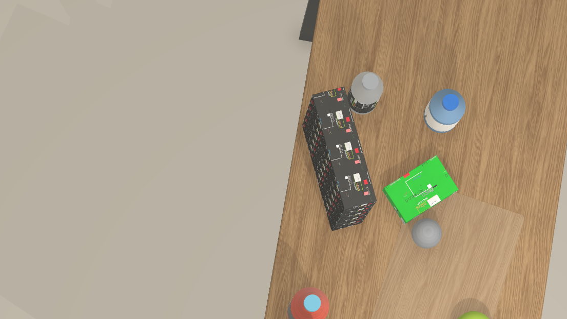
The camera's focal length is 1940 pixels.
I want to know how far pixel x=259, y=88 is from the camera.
Approx. 461cm.
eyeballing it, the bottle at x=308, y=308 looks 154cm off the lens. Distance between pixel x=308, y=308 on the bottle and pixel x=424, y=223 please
Approx. 32cm.
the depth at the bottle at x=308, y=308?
Approx. 344cm.
